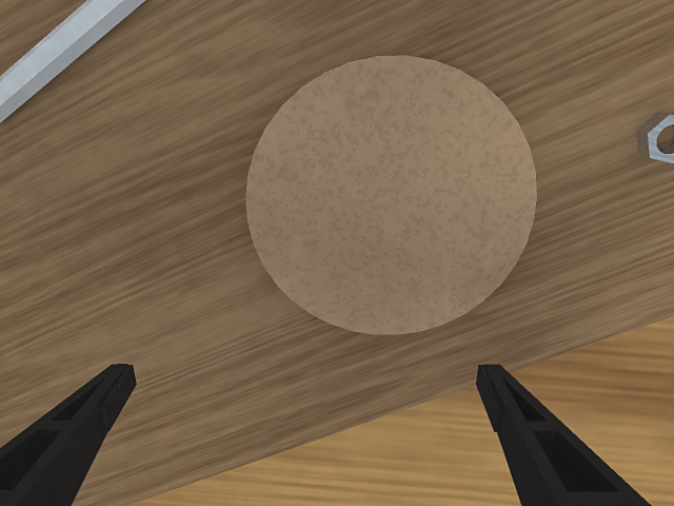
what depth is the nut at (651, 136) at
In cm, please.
~14.7cm
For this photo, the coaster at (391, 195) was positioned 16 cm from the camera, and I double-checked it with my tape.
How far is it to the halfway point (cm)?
8cm
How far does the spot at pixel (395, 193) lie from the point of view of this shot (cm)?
~16cm
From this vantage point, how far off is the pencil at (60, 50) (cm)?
~14.3cm
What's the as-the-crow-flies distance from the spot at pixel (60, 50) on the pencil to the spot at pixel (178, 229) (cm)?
~6.2cm
